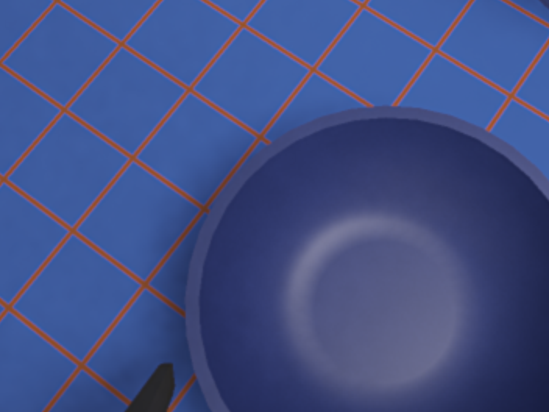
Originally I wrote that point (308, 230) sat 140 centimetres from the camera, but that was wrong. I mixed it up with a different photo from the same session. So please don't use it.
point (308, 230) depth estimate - 17 centimetres.
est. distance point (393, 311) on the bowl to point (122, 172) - 8.1 centimetres.
